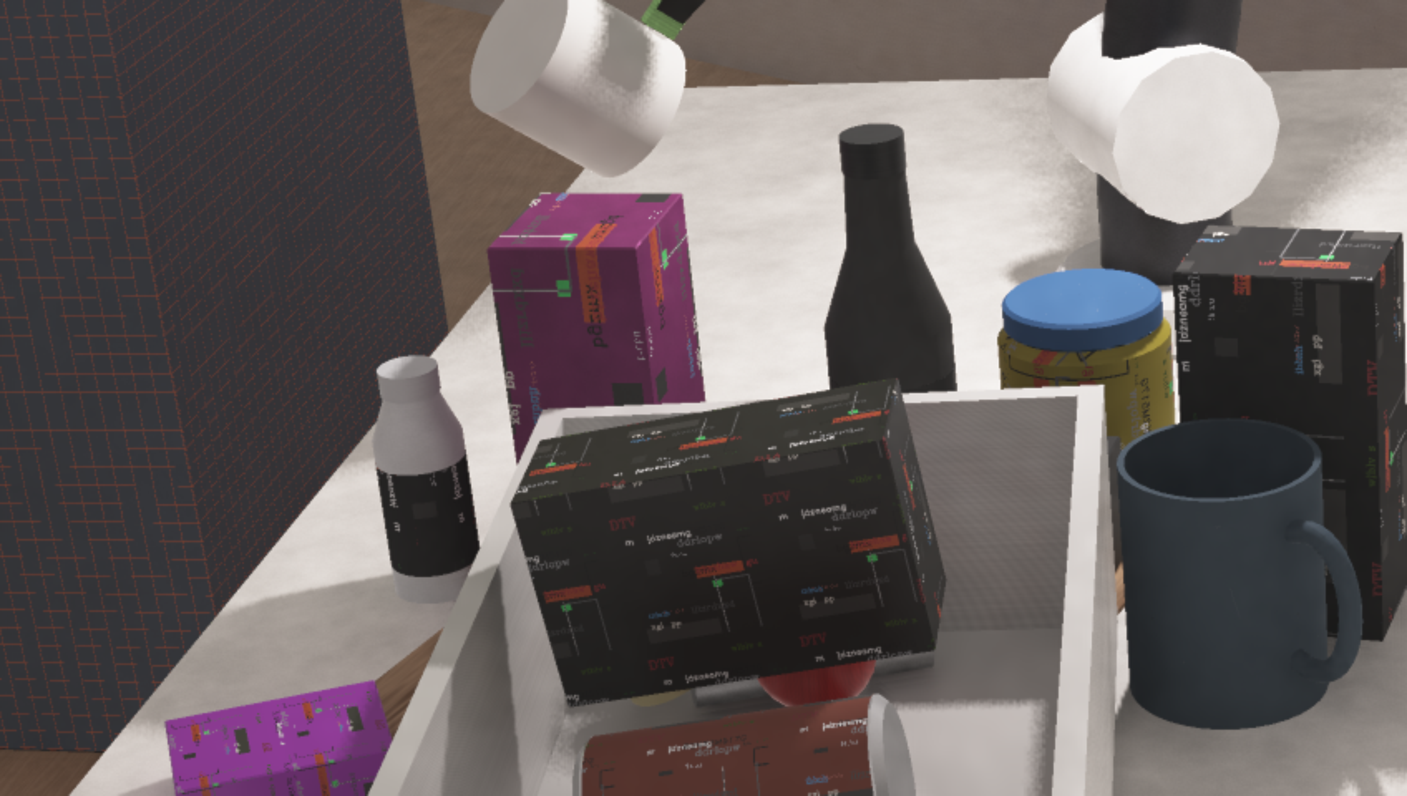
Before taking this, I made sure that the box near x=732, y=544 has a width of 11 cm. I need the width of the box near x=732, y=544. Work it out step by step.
Real size = 11.0 cm (as stated)
Answer: 11.0 cm
